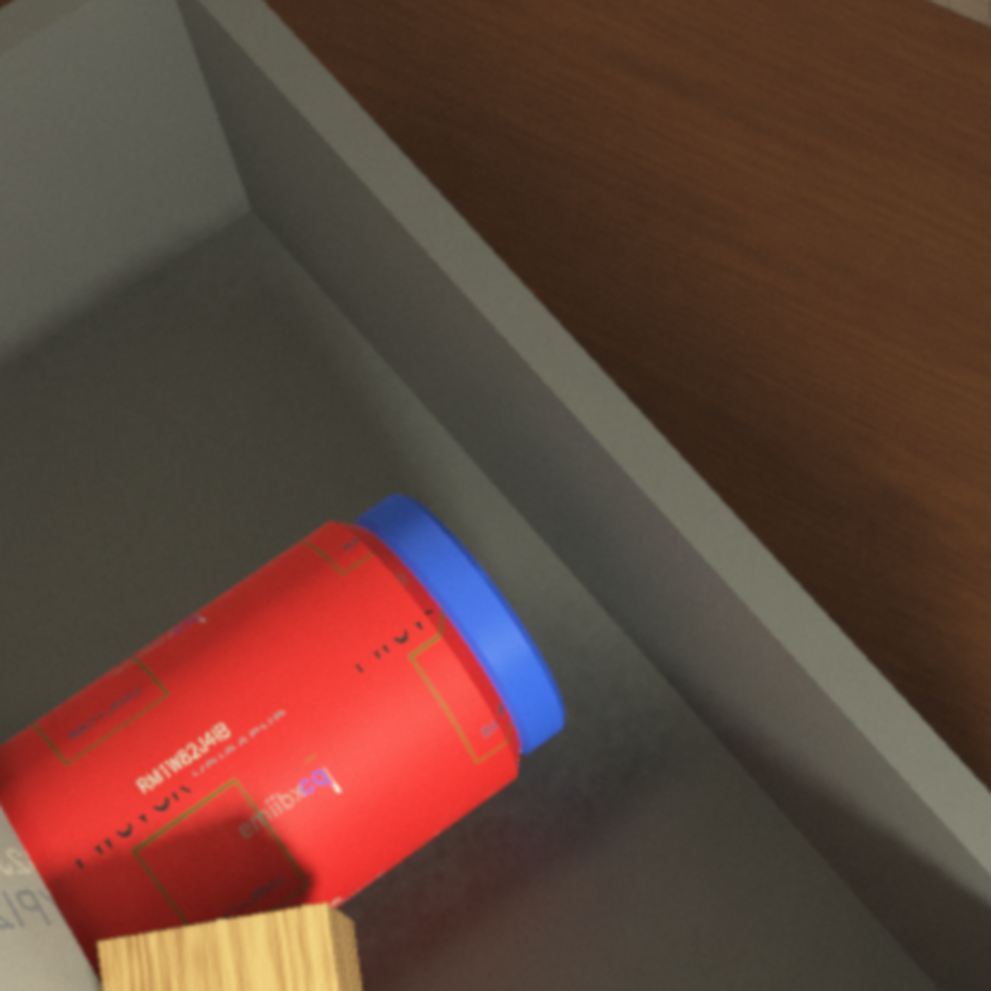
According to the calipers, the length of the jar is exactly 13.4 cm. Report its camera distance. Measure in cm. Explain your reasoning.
True span ≈ 13.4 cm, as given
Opposite edges: (57, 902), (501, 599)
Span in pixels = sqrt((501 - 57)^2 + (902 - 599)^2) = 538 px
Focal length ≈ 2930 px
Distance from the camera = focal length * true span / span in pixels = 2930 * 13.4 / 538 = 73.0 cm
